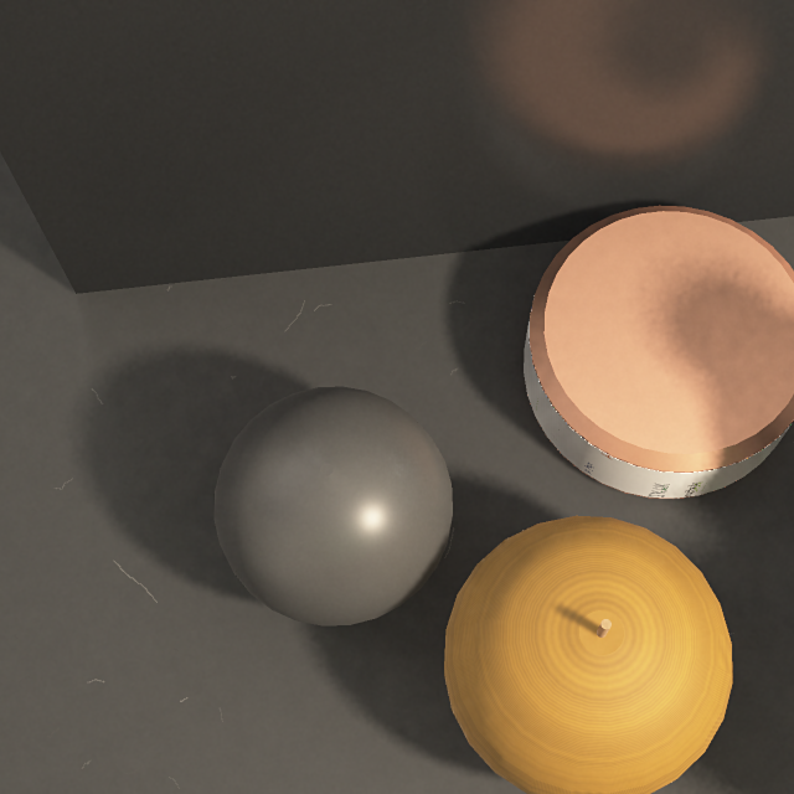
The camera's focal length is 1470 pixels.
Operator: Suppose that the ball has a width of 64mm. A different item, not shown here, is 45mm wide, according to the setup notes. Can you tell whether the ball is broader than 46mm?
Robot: yes
